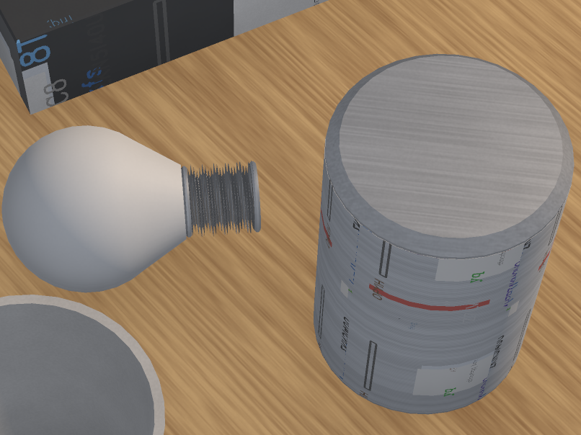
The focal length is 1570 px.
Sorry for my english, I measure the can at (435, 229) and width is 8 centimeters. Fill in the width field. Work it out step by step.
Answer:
Physical size ≈ 8.0 cm, as given
Answer: 8.0 cm
